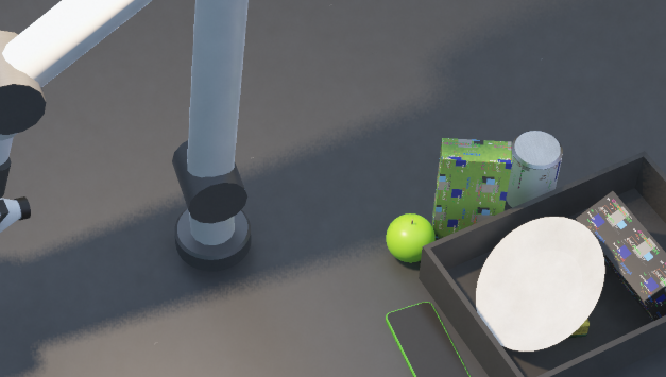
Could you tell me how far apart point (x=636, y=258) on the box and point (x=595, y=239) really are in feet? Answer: 0.2 feet
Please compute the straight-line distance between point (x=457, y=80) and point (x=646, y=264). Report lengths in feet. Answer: 1.7 feet
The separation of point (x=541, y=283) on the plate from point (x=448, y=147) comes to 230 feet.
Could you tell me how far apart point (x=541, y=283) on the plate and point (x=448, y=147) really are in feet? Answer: It looks closer to 0.8 feet, so I'd double-check that 230 feet.
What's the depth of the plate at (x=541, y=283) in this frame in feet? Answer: 6.8 feet
